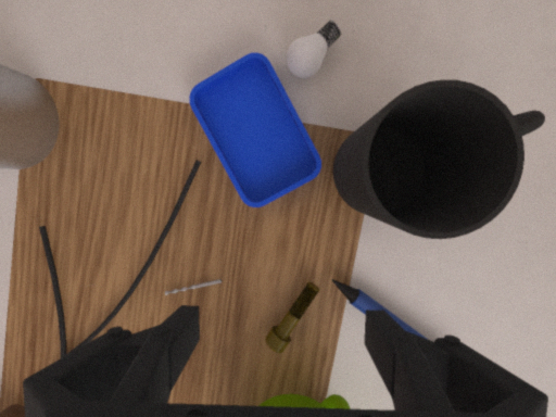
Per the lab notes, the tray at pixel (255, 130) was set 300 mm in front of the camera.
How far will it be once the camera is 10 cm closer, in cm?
20 cm

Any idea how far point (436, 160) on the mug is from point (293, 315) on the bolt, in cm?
~21.4 cm

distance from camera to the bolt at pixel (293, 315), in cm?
~30.1 cm

